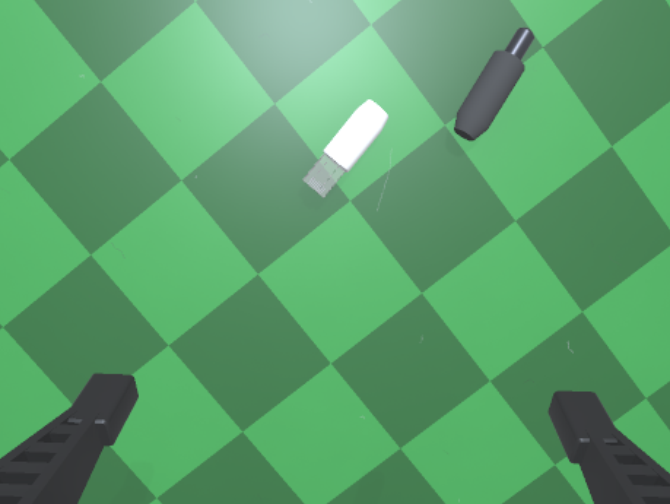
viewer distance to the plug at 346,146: 21.4 cm
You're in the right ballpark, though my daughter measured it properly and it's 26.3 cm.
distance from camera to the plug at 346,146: 26.3 cm
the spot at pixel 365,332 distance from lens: 28.6 cm
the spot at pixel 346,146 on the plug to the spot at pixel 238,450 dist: 18.4 cm
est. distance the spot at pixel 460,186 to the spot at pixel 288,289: 11.2 cm
